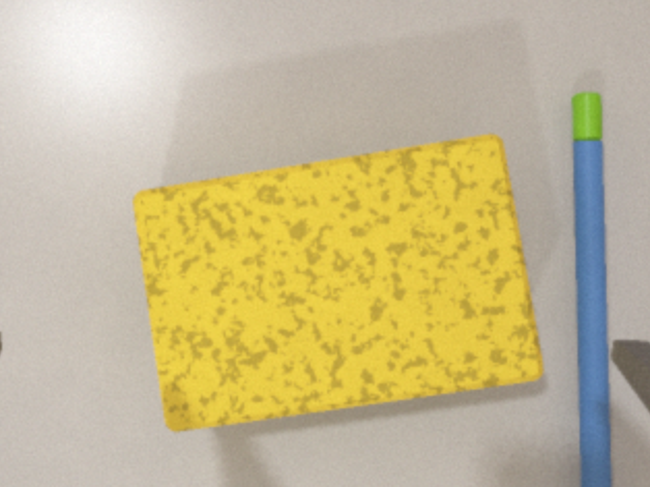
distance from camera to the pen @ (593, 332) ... 23.1 cm.
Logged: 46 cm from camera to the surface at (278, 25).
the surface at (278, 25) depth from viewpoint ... 46 cm.
